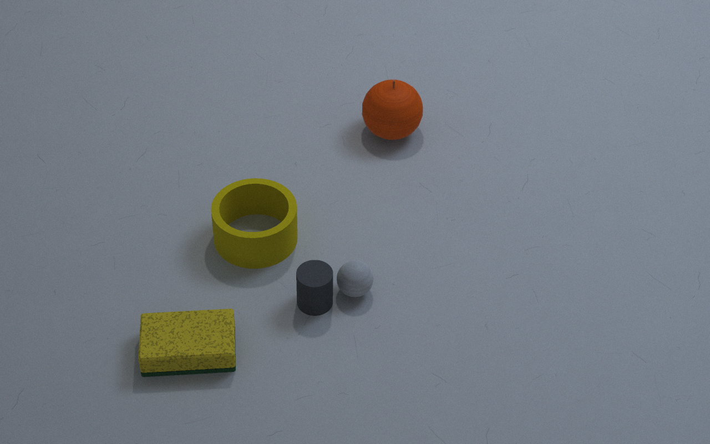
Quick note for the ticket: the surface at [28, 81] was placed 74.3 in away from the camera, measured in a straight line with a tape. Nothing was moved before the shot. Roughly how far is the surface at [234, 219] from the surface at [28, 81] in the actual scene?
18.7 in

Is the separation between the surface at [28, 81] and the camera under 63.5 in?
no

